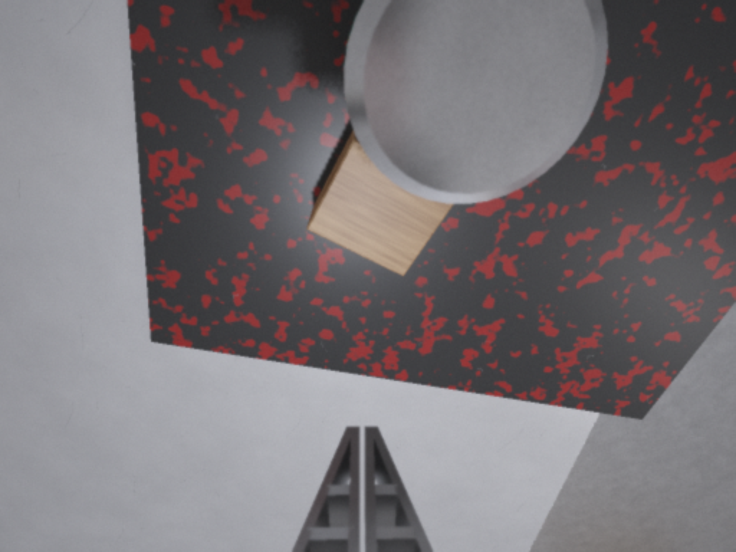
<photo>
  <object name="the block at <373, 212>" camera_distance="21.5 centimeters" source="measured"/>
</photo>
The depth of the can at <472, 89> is 8.7 centimeters.
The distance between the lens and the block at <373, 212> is 21.5 centimeters.
